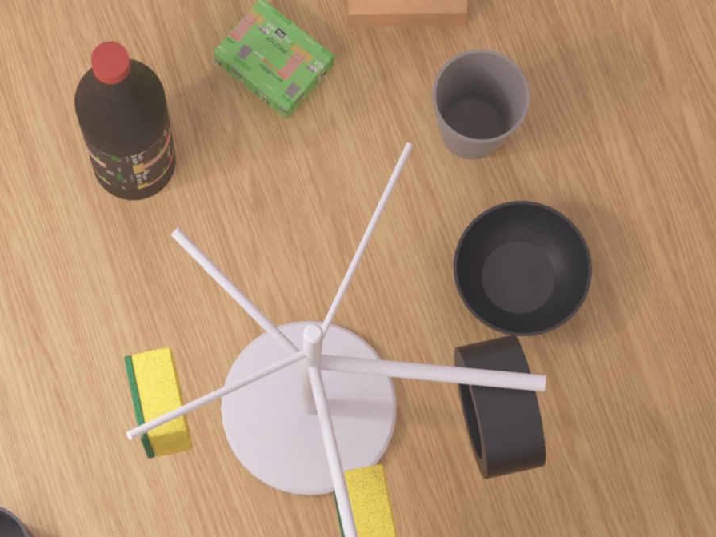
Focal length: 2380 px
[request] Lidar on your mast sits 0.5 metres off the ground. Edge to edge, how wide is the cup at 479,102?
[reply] 0.09 metres
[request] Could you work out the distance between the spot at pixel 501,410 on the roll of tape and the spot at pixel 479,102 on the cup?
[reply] 0.4 metres
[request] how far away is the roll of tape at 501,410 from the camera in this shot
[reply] 1.87 metres
